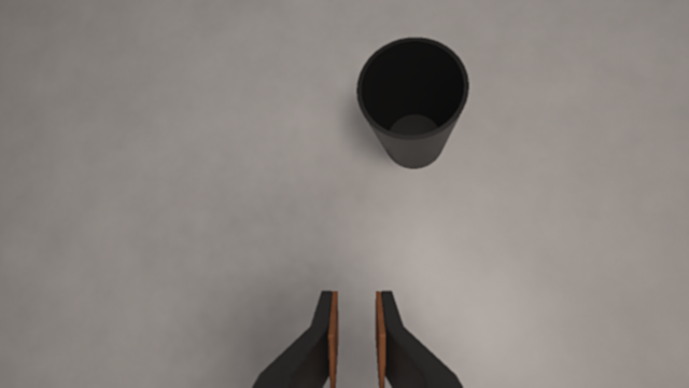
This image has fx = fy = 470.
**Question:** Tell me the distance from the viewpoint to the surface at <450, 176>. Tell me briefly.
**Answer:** Roughly 38.1 cm.

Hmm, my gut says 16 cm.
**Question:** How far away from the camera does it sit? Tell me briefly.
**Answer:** Roughly 38.1 cm.

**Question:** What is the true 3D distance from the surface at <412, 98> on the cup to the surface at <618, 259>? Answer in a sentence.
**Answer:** The distance is about 19.5 cm.

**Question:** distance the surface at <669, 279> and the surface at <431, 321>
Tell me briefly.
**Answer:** approx 17.4 cm

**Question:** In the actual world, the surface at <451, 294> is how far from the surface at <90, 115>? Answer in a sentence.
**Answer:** They're about 37.2 cm apart.

